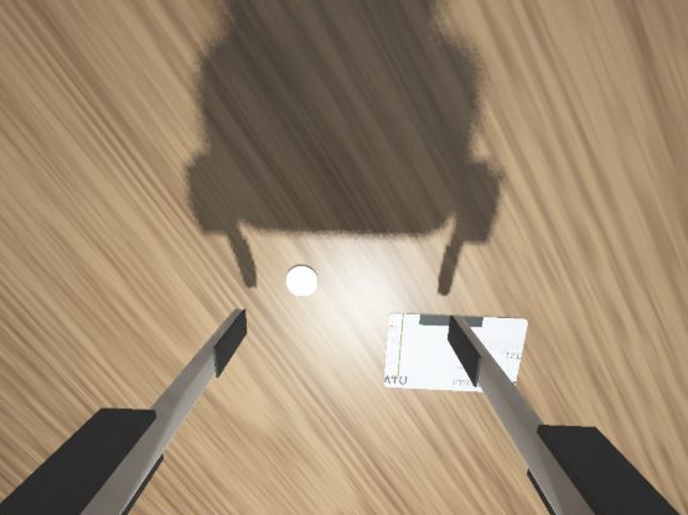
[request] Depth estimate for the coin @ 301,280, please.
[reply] about 19.8 centimeters
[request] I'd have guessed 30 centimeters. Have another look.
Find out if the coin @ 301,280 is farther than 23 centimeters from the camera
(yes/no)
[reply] no
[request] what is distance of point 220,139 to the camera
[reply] about 18.1 centimeters
